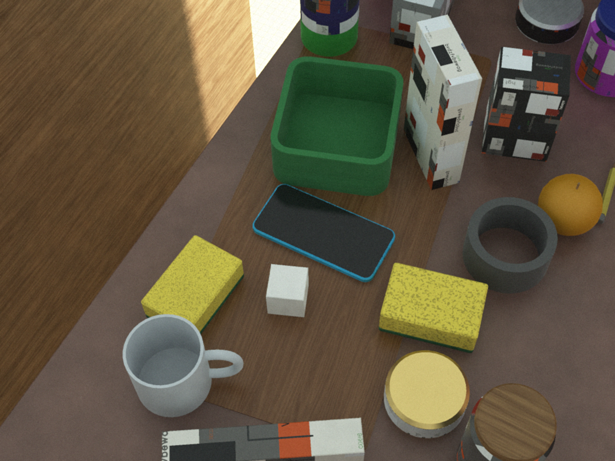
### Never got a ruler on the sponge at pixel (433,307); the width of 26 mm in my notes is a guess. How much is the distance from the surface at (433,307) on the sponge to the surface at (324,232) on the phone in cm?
16.3

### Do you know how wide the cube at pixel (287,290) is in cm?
4.3

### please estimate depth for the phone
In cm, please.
105.5

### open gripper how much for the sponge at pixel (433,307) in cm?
10.2

